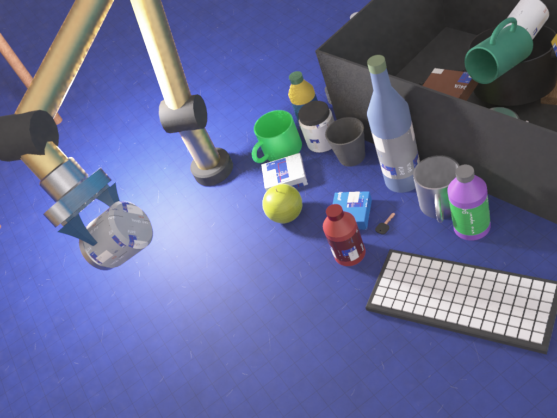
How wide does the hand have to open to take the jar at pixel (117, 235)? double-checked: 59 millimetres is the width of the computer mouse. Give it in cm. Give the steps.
Depth ≈ 105.6 cm
Edges: (99, 215), (131, 257)
Apparent size = √((131 − 99)² + (257 − 215)²) = 53 px
Focal length ≈ 660 px
True size = depth × apparent size ÷ focal length = 105.6 × 53 ÷ 660 = 8.5 cm
